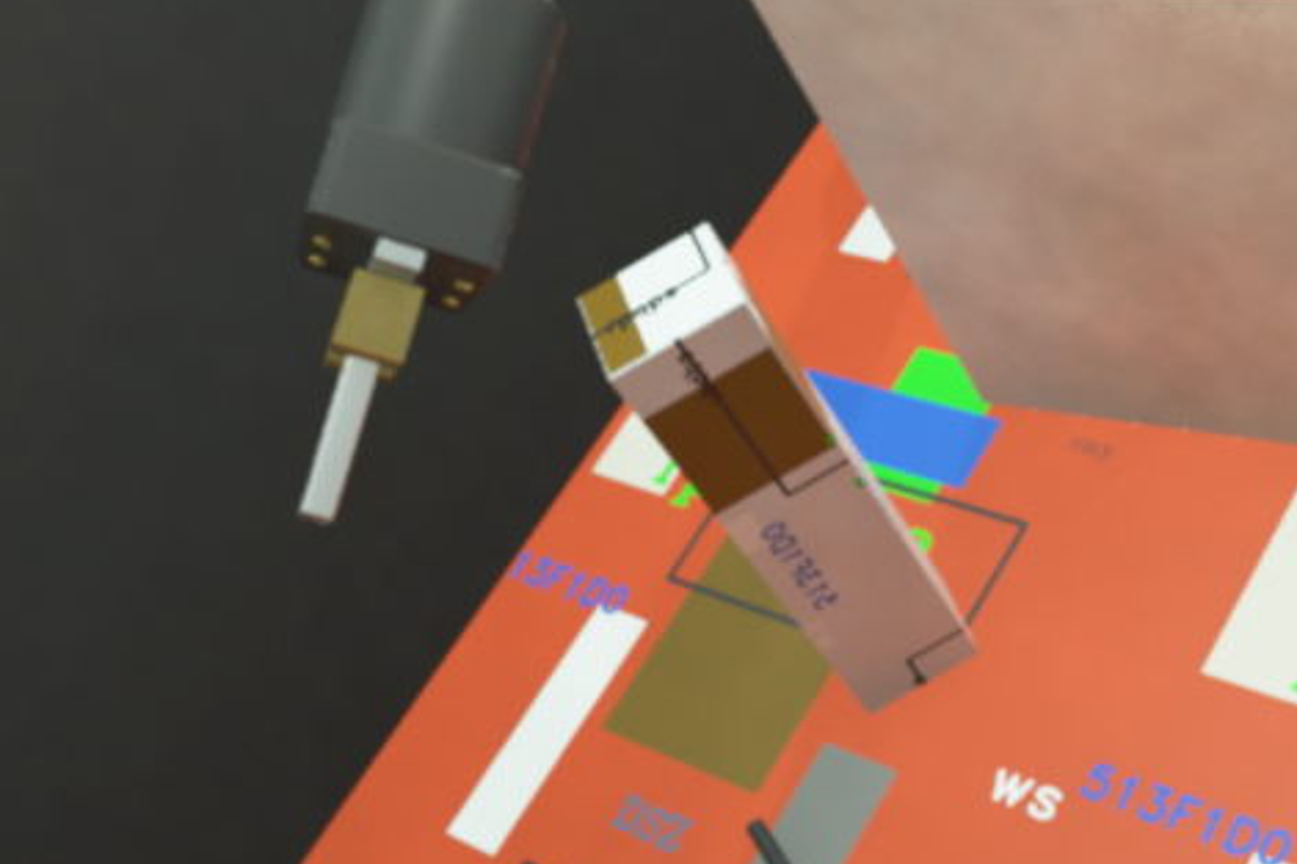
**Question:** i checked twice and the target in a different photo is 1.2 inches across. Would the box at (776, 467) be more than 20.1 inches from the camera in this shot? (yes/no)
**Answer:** yes

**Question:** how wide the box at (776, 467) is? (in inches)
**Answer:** about 1.9 inches

